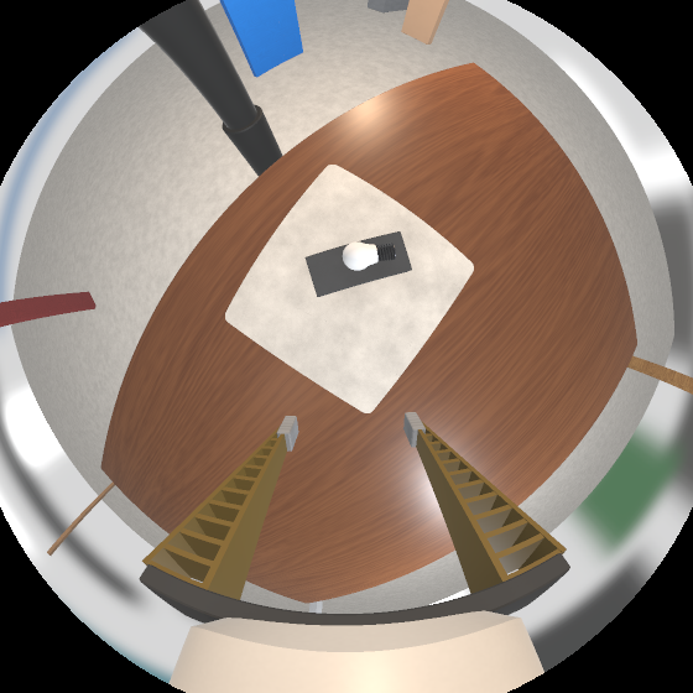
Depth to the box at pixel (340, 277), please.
~34.6 cm
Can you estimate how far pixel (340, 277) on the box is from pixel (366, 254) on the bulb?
~6 cm
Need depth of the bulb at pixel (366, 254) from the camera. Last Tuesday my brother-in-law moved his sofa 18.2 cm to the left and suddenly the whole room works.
~30.3 cm
